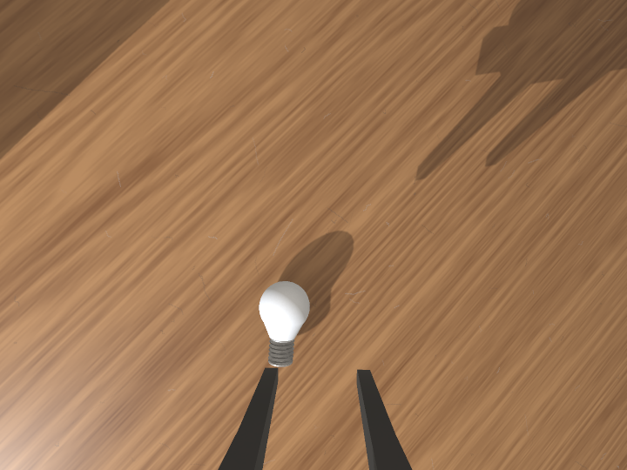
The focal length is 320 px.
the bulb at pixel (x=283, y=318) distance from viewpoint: 162 mm
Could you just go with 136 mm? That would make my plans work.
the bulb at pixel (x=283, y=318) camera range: 162 mm
